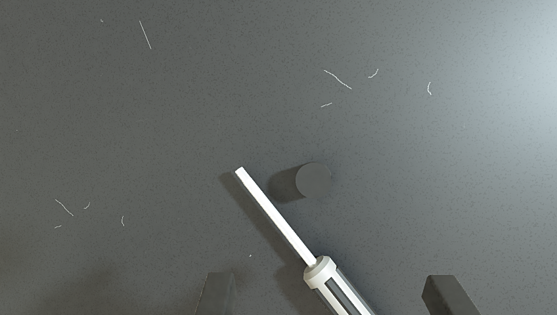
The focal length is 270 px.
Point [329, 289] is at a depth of 0.17 m.
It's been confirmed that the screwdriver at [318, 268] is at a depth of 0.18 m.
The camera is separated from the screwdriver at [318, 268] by 0.18 m.
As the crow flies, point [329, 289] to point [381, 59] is 0.16 m.
